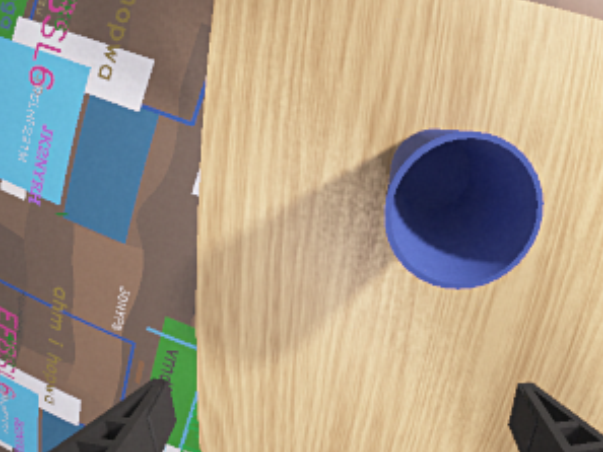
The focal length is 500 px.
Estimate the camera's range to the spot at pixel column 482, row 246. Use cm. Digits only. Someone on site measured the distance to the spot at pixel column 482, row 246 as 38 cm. 38
